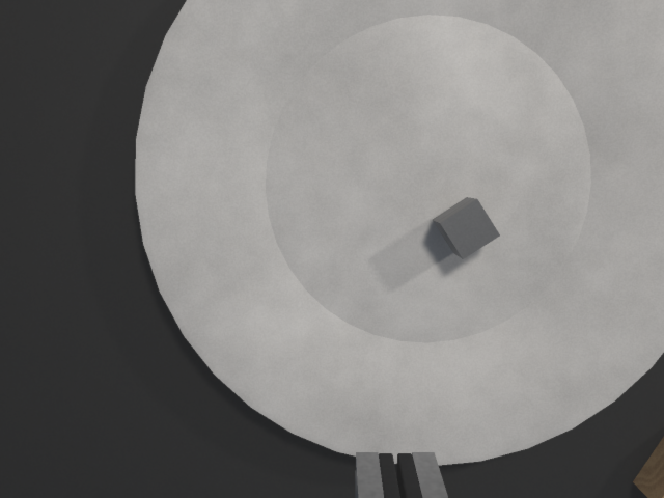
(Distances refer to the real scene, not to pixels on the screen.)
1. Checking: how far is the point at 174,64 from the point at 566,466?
10.6 inches
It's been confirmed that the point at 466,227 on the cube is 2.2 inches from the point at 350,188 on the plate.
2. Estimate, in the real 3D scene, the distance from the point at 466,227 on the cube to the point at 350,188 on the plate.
2.2 inches
